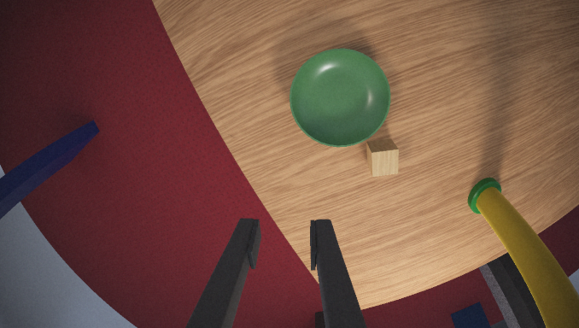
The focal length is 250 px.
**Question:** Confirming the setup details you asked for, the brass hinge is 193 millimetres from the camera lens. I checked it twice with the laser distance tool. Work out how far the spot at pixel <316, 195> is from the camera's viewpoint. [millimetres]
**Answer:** 474 millimetres

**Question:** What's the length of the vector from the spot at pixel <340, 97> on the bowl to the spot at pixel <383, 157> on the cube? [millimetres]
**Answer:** 118 millimetres

